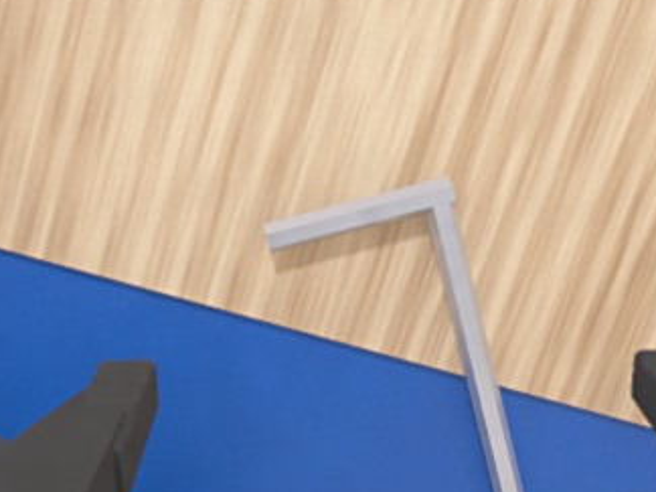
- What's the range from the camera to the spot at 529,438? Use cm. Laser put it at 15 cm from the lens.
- 15 centimetres
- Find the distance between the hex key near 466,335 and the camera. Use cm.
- 13.9 centimetres
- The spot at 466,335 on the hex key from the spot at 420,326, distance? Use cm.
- 0.8 centimetres
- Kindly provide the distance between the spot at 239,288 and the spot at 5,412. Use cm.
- 4.2 centimetres
